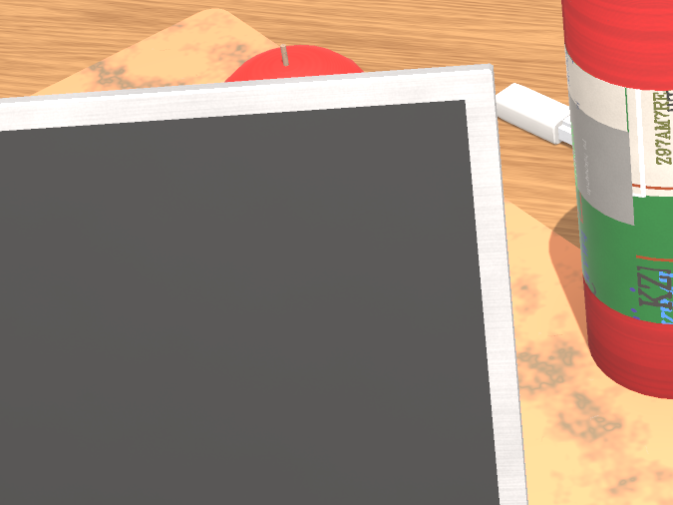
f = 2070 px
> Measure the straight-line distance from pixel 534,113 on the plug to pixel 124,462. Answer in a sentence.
They're about 34.5 cm apart.
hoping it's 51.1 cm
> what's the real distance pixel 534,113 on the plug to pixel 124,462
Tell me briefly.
Around 34.5 cm.
